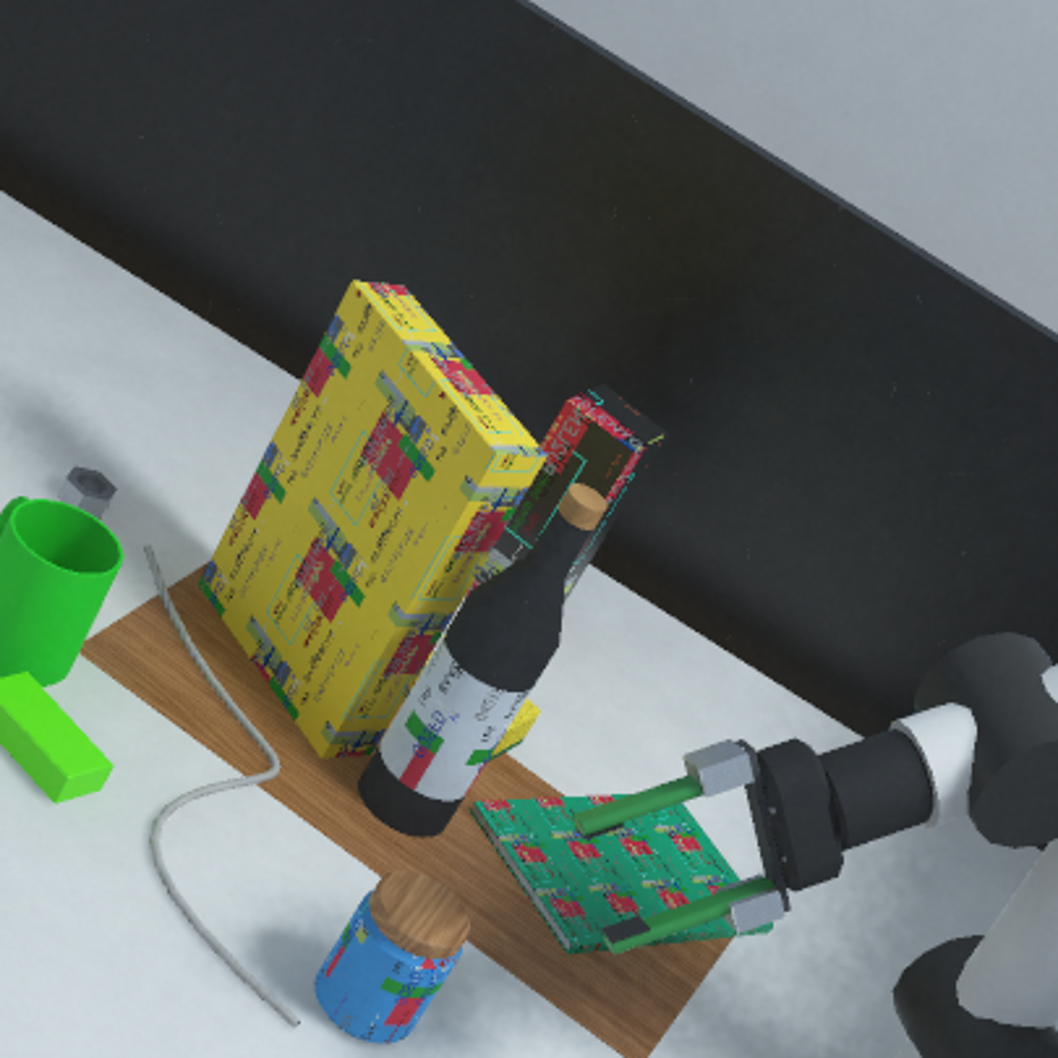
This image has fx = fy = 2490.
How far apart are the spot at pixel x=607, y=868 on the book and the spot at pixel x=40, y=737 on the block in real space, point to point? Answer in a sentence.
From the spot at pixel x=607, y=868 on the book to the spot at pixel x=40, y=737 on the block it is 0.48 metres.
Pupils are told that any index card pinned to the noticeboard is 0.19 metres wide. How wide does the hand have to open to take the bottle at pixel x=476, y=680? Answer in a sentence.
In reality, the bottle at pixel x=476, y=680 is 0.07 metres wide.
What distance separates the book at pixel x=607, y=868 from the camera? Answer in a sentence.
The book at pixel x=607, y=868 sits 1.95 metres from the camera.
